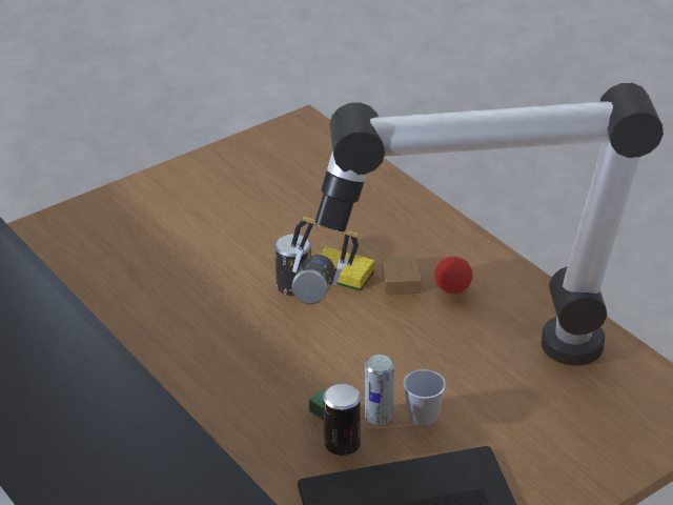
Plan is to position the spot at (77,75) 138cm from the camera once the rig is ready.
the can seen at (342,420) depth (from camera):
254cm
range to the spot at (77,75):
496cm
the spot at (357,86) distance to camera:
488cm
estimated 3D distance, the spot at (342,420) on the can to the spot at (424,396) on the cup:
21cm
